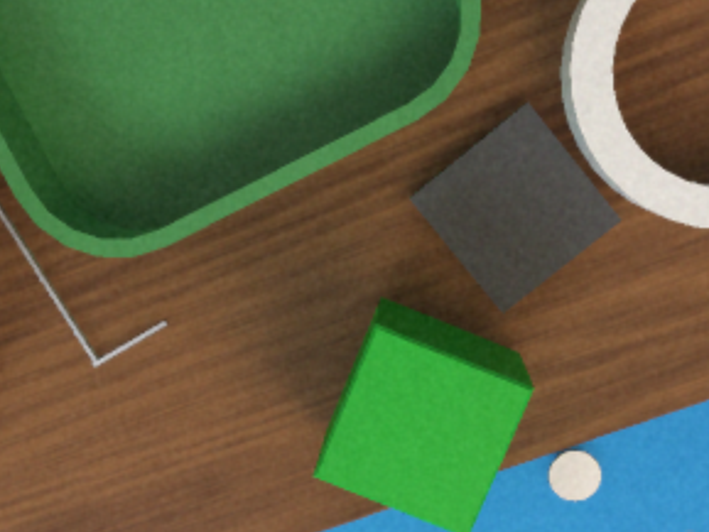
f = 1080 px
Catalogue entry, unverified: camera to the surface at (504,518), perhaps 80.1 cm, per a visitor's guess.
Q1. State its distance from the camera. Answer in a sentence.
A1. Measured from the camera, the surface at (504,518) is 38.8 cm away.

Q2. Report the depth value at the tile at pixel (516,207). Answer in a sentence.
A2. The scene depth at the tile at pixel (516,207) is 36.6 cm.

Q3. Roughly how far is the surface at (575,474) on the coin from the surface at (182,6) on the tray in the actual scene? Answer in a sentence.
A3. Between the surface at (575,474) on the coin and the surface at (182,6) on the tray, the distance is 21.3 cm.

